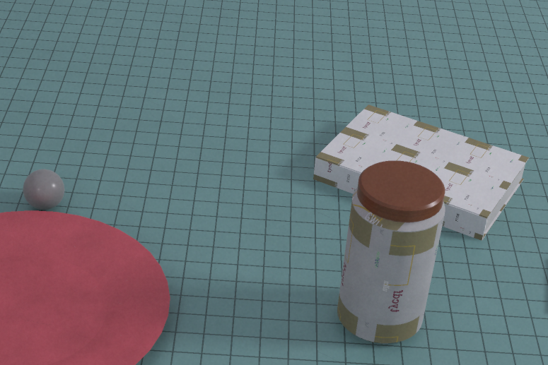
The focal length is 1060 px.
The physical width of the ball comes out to 4 cm.
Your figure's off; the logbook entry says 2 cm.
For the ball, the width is 2 cm.
